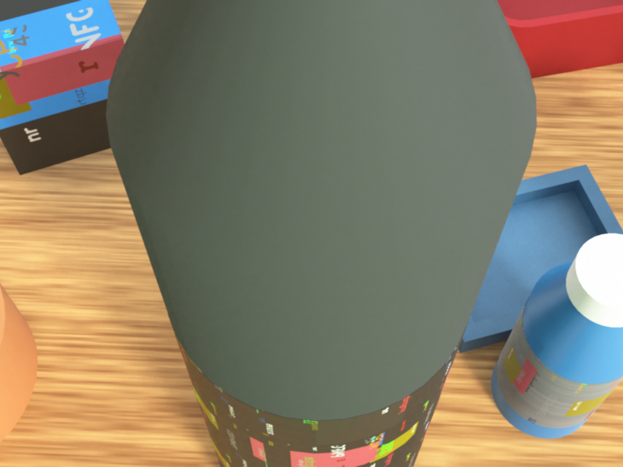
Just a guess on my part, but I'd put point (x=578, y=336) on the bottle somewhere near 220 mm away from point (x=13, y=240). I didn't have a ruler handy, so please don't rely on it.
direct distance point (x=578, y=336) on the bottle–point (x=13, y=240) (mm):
278
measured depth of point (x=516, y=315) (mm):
387
